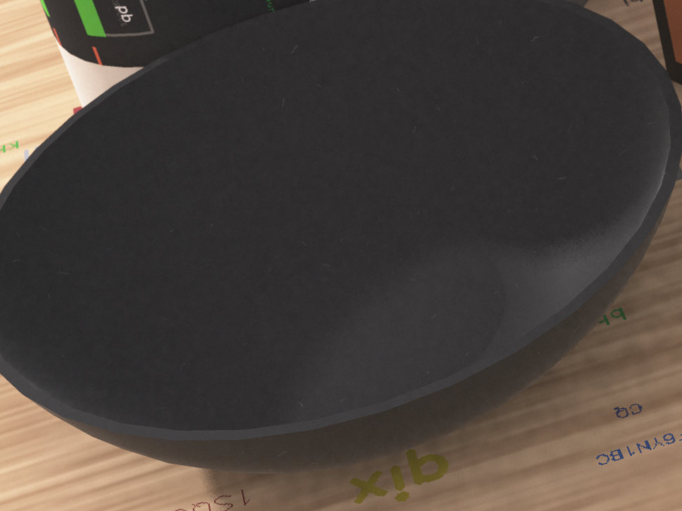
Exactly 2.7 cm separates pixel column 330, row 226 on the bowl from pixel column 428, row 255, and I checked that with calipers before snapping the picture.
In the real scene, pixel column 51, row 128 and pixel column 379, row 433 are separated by 19.9 cm, point to point.
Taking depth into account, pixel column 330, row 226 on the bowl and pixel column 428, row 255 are 2.7 cm apart.
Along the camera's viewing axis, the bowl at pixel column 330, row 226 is 47.8 cm out.
